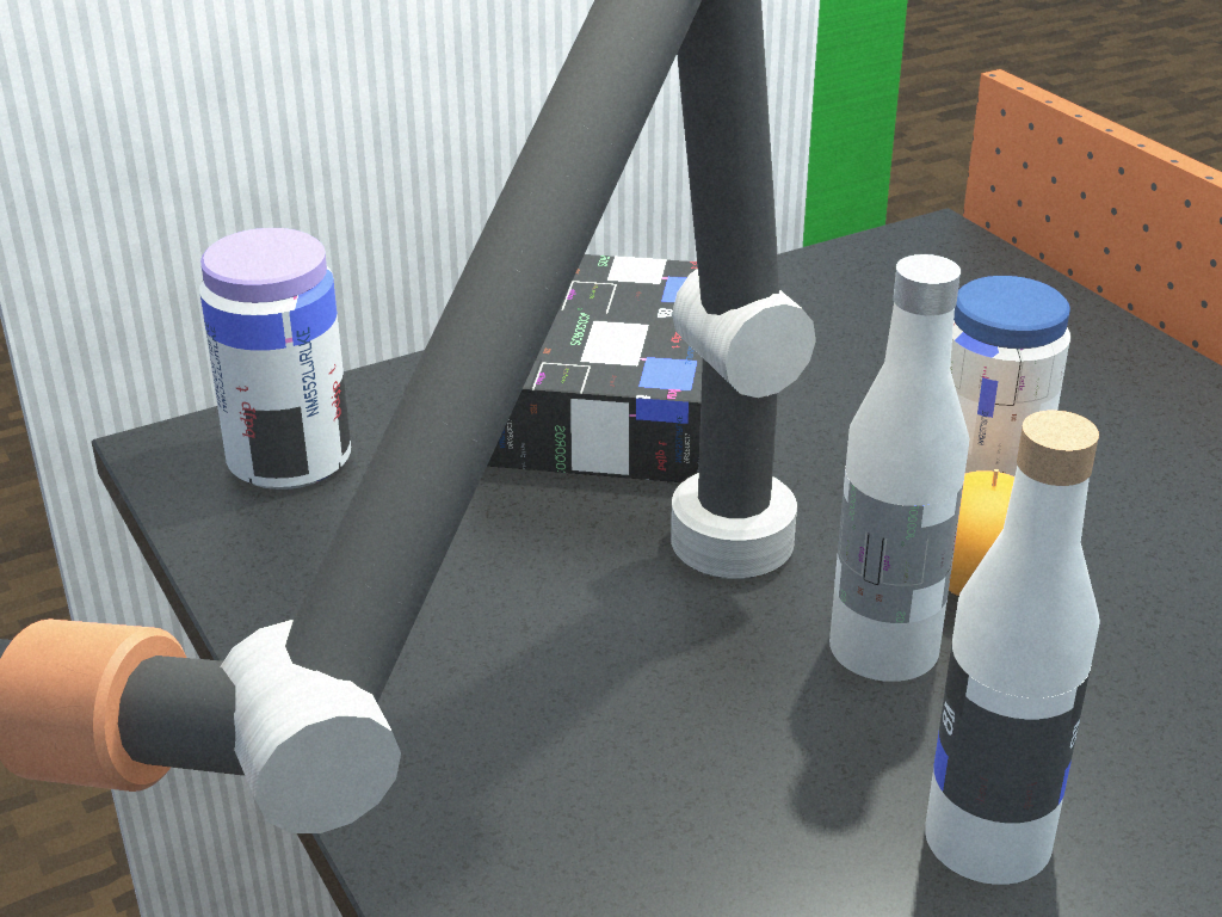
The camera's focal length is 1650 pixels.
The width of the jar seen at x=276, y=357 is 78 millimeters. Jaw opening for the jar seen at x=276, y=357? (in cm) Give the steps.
True size = 7.8 cm (as stated)
There's nothing to calculate: the width is 7.8 cm.
